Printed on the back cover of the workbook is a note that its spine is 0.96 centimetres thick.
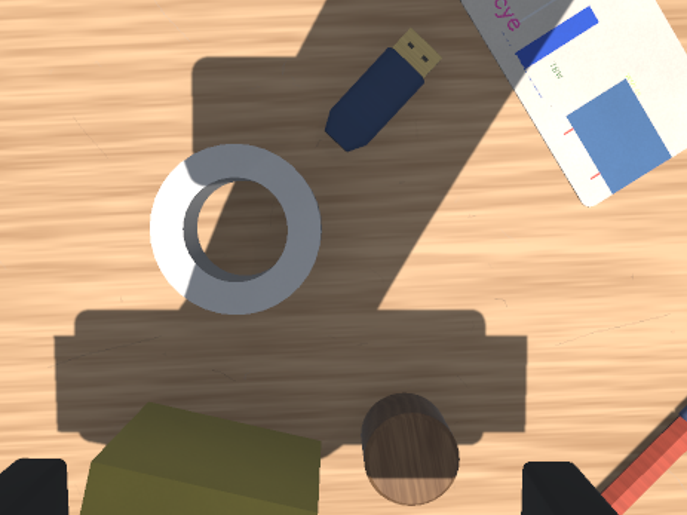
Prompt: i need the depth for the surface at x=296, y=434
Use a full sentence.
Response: Relative to the camera, the surface at x=296, y=434 sits at a depth of 20.1 centimetres.

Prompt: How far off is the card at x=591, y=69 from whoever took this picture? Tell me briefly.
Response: The card at x=591, y=69 is at a depth of 19.3 centimetres.

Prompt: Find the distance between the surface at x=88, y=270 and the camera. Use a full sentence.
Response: Seen from the camera, the surface at x=88, y=270 lies at a depth of 19.5 centimetres.

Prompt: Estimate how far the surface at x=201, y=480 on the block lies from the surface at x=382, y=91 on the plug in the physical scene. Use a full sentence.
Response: As the crow flies, the surface at x=382, y=91 on the plug to the surface at x=201, y=480 on the block is 12.7 centimetres.

